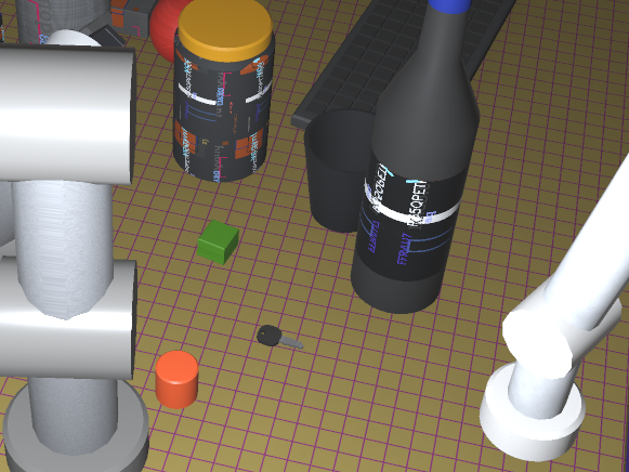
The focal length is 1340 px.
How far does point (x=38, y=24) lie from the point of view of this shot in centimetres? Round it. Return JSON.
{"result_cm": 120}
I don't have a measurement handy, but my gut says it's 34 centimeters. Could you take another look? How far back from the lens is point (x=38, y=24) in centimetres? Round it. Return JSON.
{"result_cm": 120}
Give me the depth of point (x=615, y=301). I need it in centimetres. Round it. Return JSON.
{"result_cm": 94}
